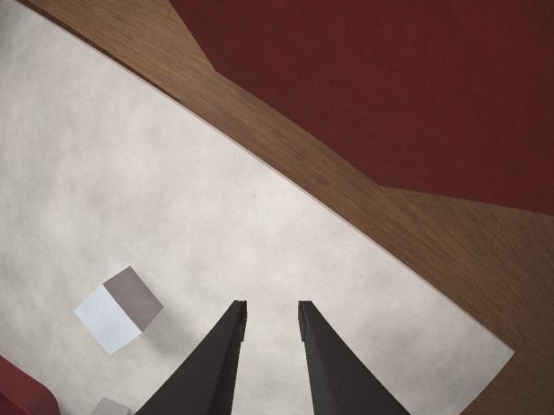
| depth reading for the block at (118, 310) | 7 in. |
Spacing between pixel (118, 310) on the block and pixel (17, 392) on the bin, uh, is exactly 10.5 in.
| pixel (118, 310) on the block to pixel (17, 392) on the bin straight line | 10.5 in. |
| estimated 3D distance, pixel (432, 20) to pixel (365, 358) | 12 in. |
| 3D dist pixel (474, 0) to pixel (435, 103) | 7.3 in. |
